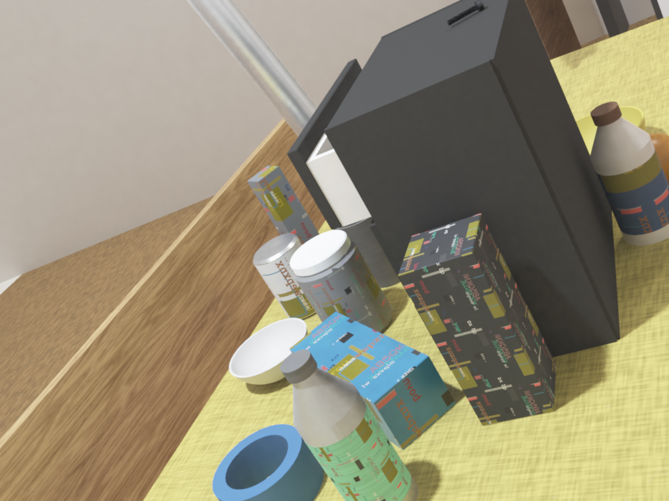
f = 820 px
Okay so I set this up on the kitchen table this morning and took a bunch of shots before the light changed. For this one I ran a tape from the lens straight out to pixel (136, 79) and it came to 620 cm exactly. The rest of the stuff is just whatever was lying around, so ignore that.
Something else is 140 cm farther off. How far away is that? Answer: 760 cm
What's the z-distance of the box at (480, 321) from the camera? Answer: 96 cm
